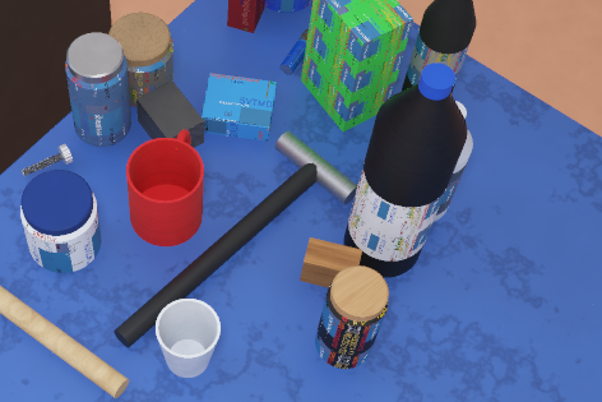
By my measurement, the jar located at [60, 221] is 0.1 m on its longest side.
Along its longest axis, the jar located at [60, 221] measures 0.1 m.
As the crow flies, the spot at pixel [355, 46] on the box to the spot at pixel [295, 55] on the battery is 0.15 m.
